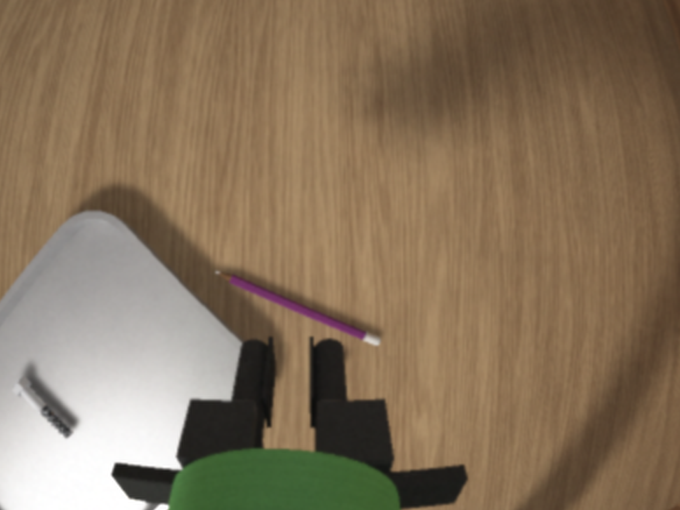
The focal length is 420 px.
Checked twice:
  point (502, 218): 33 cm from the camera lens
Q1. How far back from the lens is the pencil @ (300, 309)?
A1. It's 28.4 cm away.

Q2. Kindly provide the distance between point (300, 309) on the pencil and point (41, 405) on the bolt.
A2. I get 20.5 cm.

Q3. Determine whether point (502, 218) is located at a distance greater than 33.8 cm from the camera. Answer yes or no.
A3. No

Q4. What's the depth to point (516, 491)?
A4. 32.3 cm from the camera.

